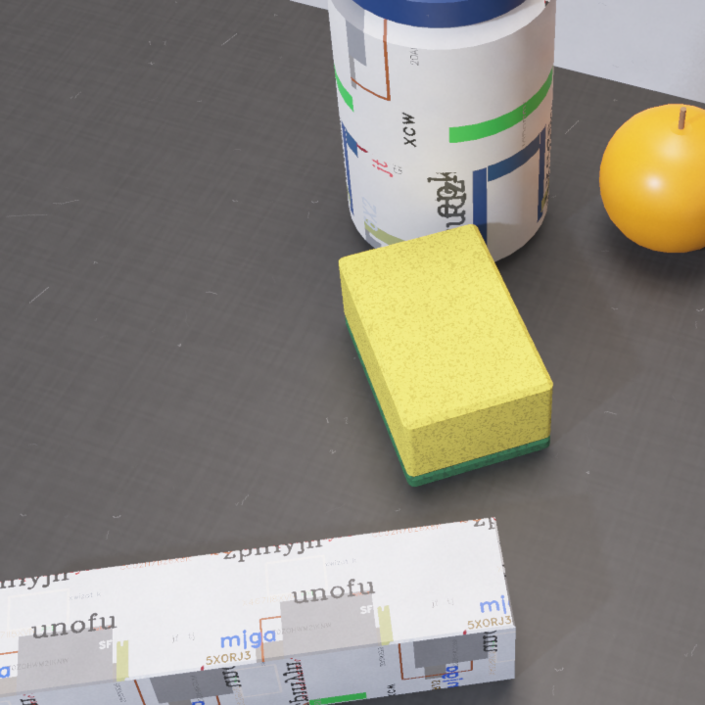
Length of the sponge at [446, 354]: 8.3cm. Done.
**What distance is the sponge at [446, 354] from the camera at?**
50.3cm

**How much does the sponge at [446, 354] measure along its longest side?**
8.3cm

